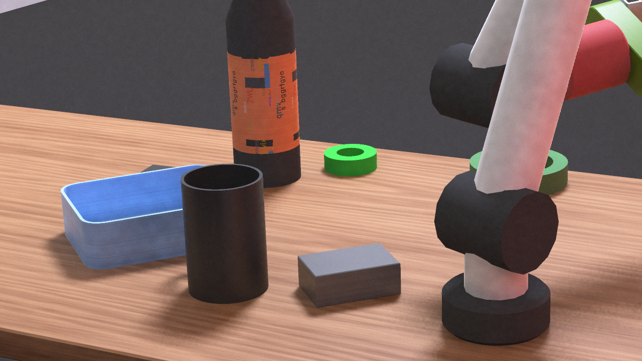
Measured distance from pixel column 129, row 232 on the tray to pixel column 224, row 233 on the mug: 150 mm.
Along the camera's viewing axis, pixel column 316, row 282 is 1315 mm out.
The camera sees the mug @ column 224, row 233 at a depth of 1317 mm.
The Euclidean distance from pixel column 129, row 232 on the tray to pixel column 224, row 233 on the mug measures 150 mm.
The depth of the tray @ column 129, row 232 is 1427 mm.
